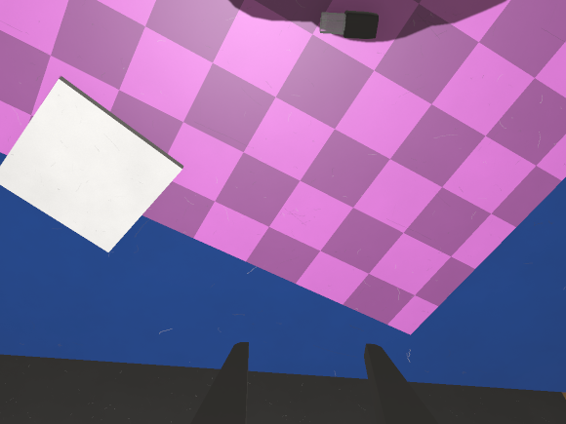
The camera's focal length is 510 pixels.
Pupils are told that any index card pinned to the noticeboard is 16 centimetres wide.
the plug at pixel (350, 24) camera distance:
31.4 centimetres.
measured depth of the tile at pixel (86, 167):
37.3 centimetres.
